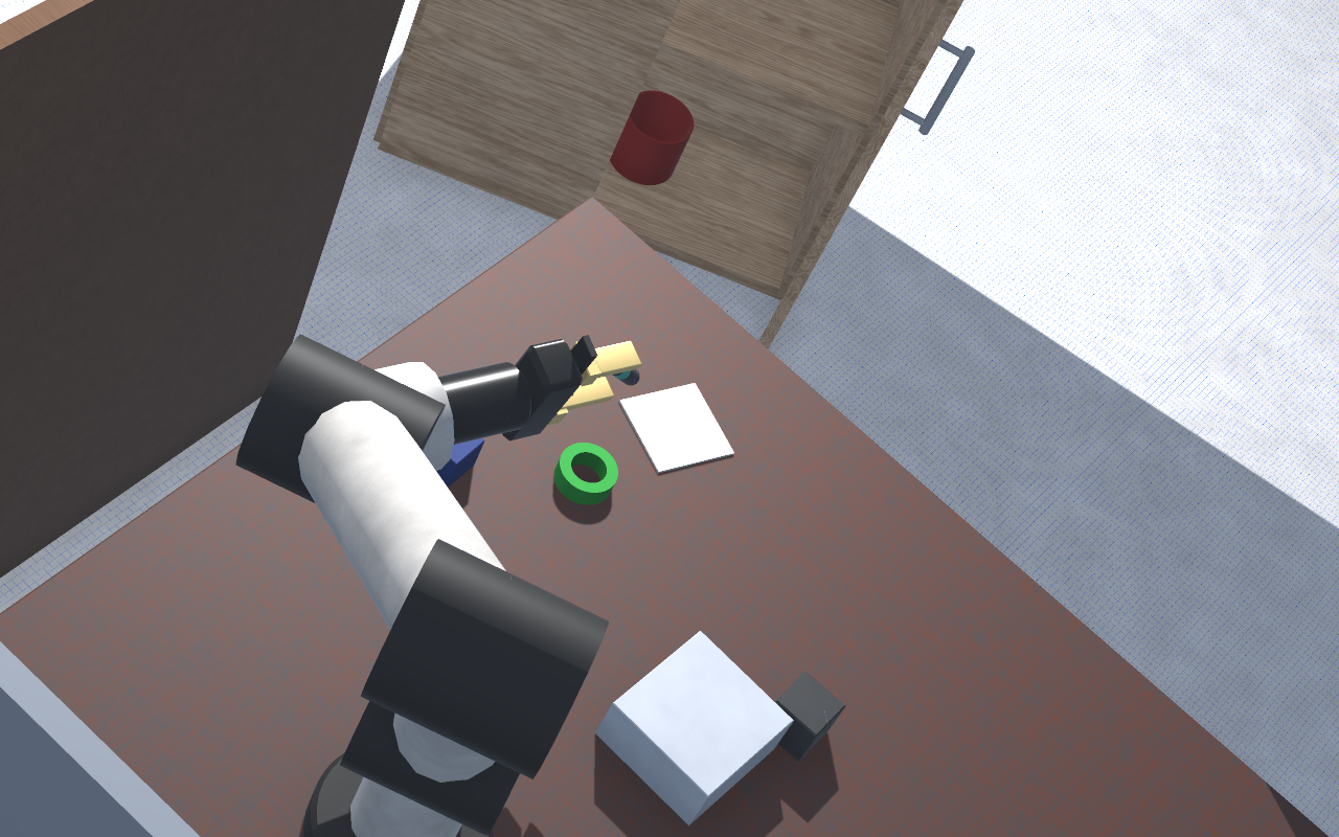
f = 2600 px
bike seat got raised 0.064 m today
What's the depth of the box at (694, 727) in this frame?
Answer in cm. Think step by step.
Actual size: about 12.1 cm
Edges: (641, 778), (745, 674)
Size in the image = sqrt((745 - 641)^2 + (778 - 674)^2) = 147 px
Distance = focal length * actual size / size in the image = 2600 * 12.1 / 147 = 214.0 cm
